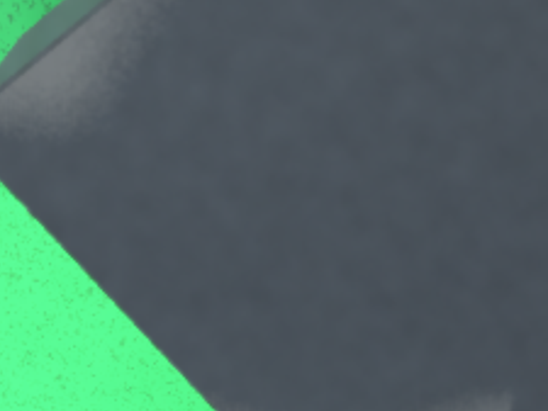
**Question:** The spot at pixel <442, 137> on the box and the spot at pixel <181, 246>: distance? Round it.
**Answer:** 4 cm

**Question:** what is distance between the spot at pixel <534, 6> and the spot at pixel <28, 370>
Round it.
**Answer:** 16 cm

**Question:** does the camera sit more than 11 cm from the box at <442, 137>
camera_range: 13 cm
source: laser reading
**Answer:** yes

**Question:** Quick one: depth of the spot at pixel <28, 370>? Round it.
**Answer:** 22 cm

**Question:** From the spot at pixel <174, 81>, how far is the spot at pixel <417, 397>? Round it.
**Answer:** 7 cm

